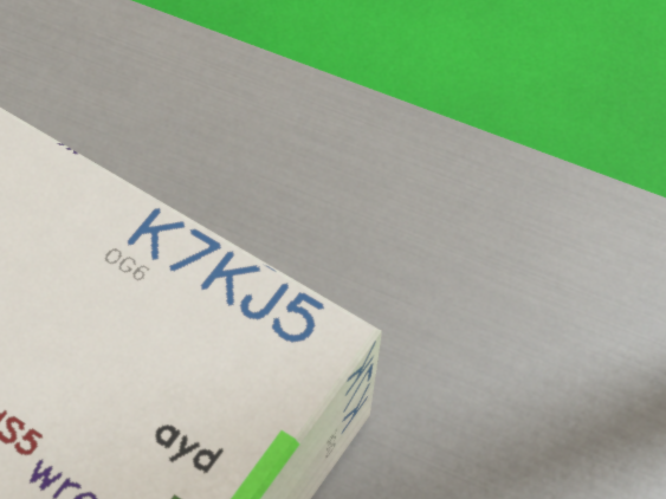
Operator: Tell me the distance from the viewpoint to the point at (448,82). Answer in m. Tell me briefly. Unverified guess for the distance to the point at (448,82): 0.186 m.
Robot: Close to 0.256 m.
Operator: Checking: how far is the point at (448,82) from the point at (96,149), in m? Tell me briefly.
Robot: The distance is about 0.06 m.
